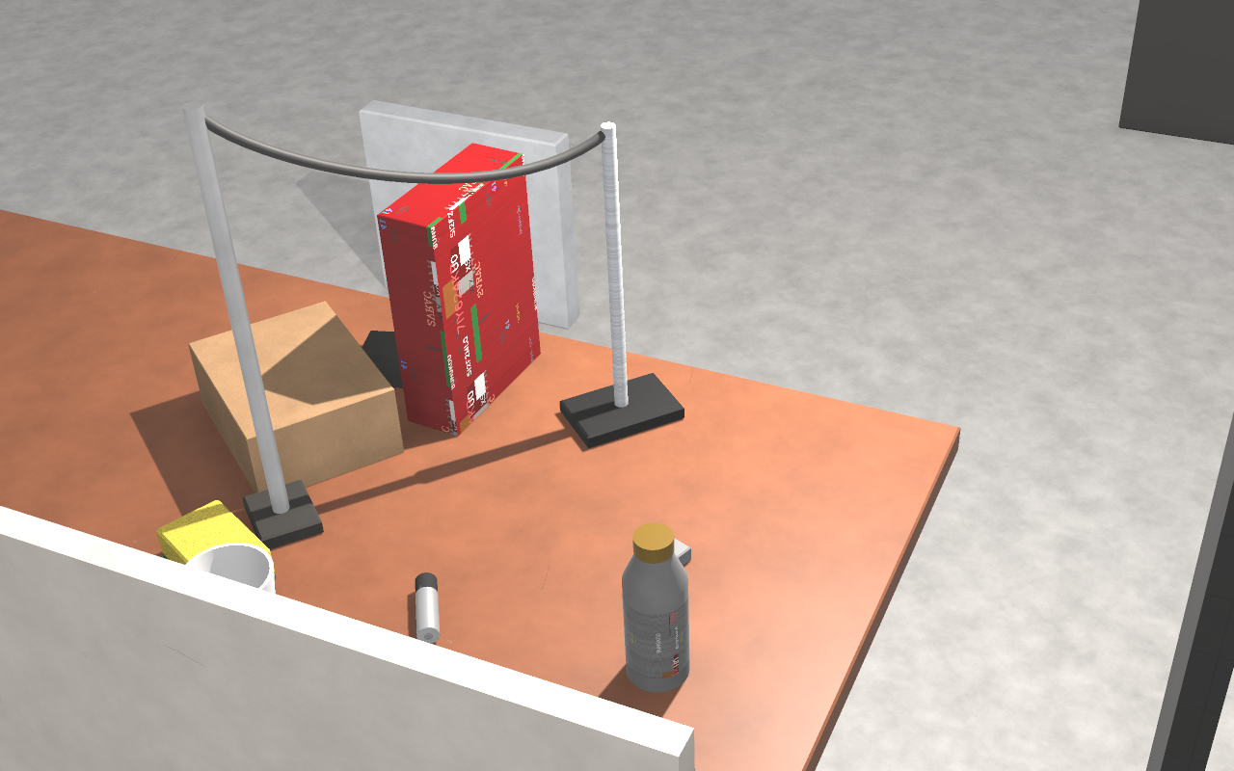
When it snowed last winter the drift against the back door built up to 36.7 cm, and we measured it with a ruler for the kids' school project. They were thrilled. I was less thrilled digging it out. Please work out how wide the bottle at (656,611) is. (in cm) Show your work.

Depth ~ 111.5 cm
Edge pixels: (623, 608), (688, 606)
Span in pixels = sqrt((688 - 623)**2 + (608 - 606)**2) = 65 px
Focal length ~ 1510 px
True span = depth * span in pixels / focal length = 111.5 * 65 / 1510 = 4.8 cm
